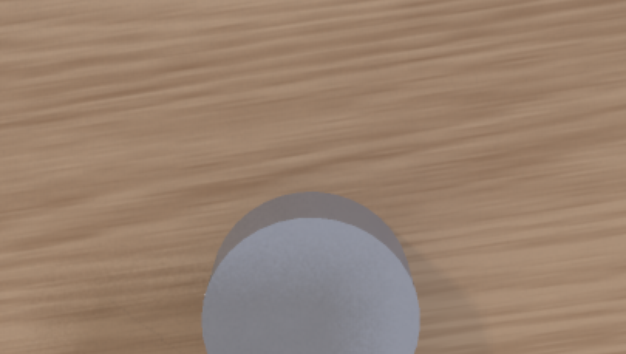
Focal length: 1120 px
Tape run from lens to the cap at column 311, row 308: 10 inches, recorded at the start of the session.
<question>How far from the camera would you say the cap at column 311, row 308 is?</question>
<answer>10 inches</answer>
